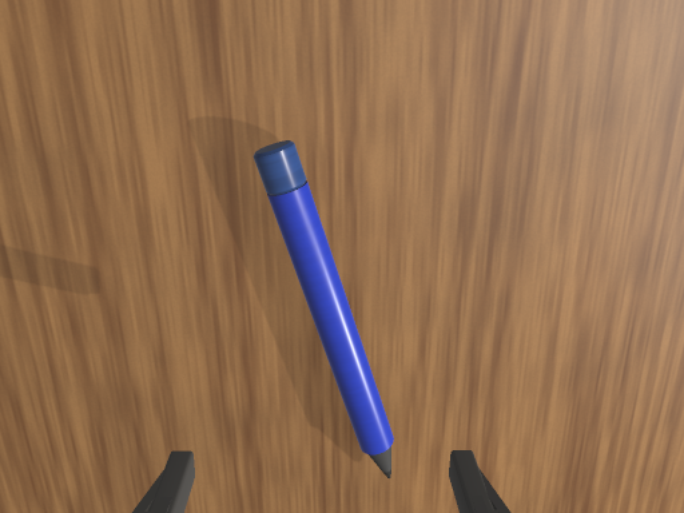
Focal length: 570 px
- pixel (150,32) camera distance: 7 inches.
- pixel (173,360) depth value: 8.6 inches.
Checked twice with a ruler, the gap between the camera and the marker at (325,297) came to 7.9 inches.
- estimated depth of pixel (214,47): 7.2 inches.
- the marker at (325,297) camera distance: 7.9 inches.
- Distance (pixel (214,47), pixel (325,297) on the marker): 3.5 inches.
